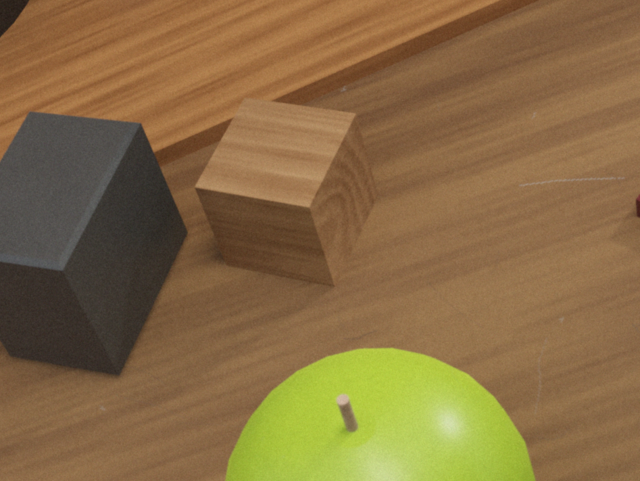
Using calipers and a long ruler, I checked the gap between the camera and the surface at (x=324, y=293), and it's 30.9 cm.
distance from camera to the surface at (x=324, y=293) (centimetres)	30.9
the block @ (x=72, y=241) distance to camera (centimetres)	28.2
